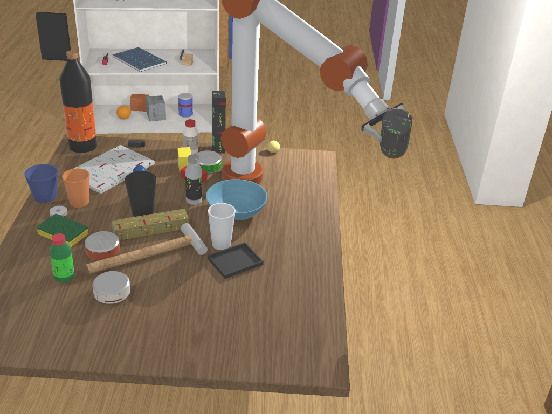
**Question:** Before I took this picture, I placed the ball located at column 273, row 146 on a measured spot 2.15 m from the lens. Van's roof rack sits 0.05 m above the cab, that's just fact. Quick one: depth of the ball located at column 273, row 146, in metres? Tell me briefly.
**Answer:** It's 2.15 m away.

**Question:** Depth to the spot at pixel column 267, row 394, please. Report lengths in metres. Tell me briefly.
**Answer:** 2.16 m from the camera.

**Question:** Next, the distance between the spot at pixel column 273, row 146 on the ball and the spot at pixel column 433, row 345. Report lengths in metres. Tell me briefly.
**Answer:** Straight line: 0.87 m.

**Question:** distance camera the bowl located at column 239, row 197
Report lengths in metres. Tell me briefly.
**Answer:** It's 1.95 m away.

